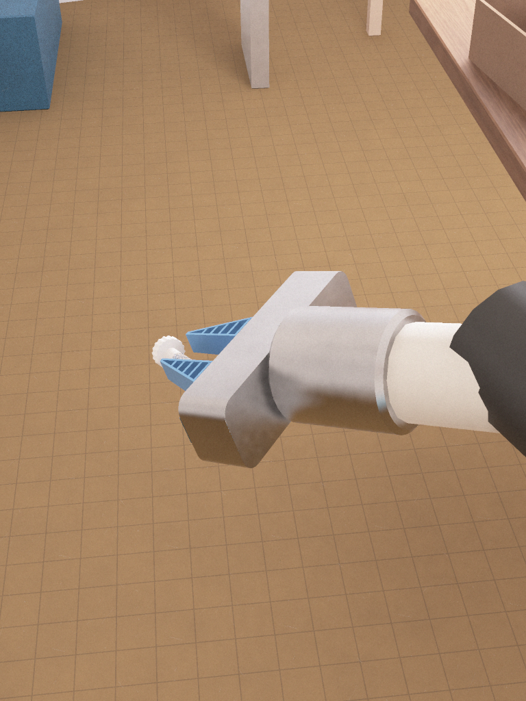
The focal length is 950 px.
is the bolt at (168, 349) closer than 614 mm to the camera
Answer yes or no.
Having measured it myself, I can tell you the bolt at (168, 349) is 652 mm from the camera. no
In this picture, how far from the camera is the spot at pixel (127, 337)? around 2103 mm
